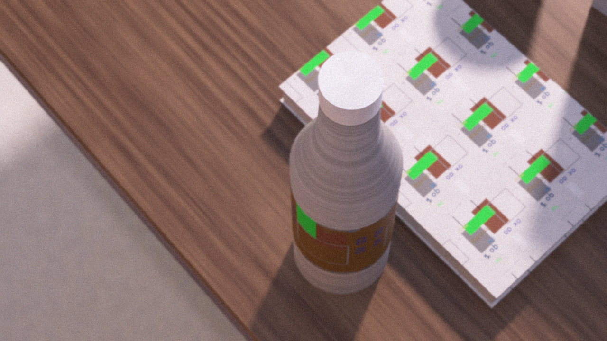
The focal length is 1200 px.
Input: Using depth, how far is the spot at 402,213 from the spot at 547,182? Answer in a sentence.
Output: The distance is about 0.093 m.
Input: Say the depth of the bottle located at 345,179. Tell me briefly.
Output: Estimated at 0.598 m.
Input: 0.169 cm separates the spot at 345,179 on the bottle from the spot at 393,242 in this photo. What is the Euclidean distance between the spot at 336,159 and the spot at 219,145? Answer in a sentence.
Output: That's roughly 0.209 m.
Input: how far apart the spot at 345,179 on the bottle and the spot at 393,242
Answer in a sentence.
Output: 0.169 cm can't be right. It looks like about 0.169 m.
